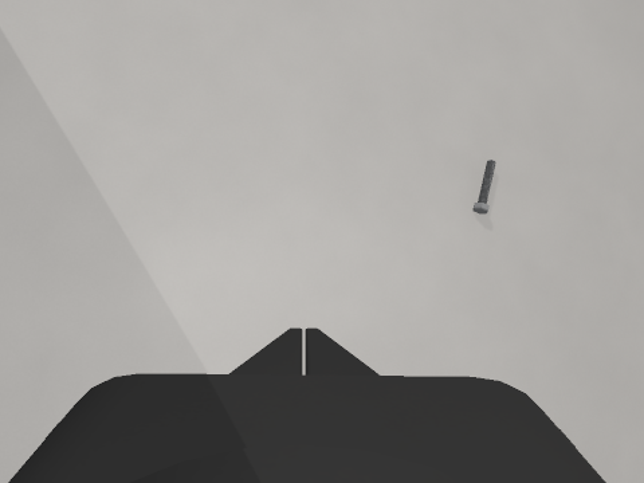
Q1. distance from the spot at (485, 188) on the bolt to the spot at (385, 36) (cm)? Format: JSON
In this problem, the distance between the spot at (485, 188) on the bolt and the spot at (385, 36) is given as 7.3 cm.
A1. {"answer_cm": 7.3}

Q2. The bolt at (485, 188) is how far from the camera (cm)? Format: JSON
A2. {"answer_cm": 18.9}

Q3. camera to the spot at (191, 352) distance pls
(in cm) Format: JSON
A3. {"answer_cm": 14.6}

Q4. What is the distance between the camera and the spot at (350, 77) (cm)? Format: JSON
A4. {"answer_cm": 18.2}

